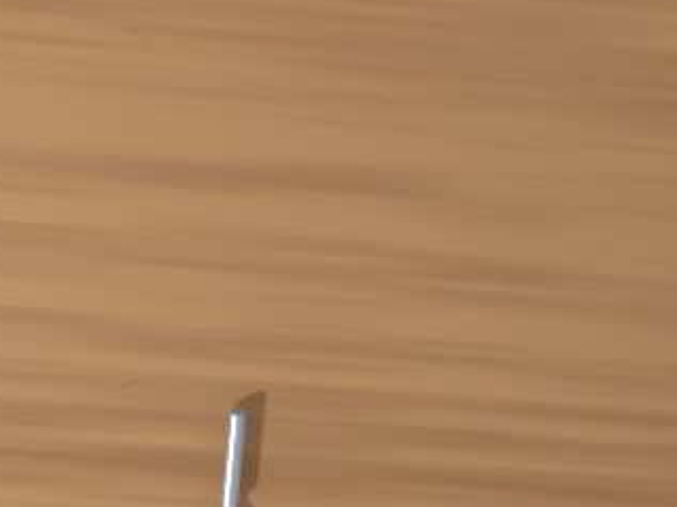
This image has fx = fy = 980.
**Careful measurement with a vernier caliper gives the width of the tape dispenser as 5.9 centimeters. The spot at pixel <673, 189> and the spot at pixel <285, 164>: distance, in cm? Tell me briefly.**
Straight line: 7.9 centimeters.

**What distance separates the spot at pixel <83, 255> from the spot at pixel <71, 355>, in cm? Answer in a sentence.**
I get 2.3 centimeters.

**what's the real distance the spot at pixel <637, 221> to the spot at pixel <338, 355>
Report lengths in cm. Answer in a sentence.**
I'd say 6.7 centimeters.

